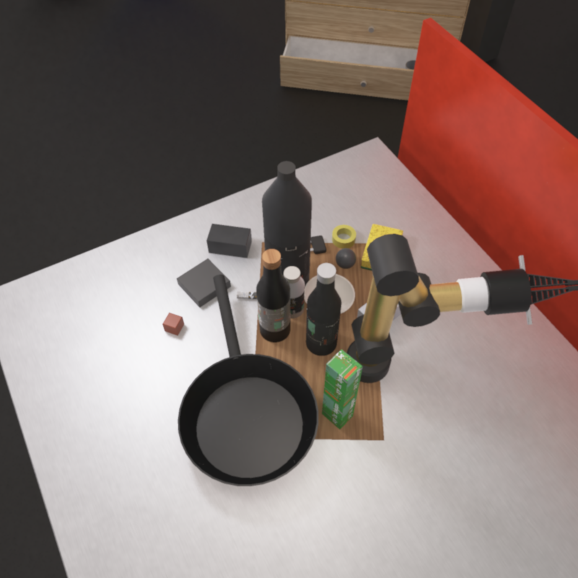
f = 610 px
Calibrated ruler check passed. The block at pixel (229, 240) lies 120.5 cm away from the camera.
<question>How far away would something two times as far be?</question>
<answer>241 cm</answer>
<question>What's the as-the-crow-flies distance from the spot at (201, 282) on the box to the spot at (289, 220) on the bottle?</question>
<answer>26.1 cm</answer>
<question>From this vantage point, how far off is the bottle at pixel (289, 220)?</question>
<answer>99.8 cm</answer>
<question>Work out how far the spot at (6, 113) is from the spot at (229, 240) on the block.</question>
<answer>196 cm</answer>
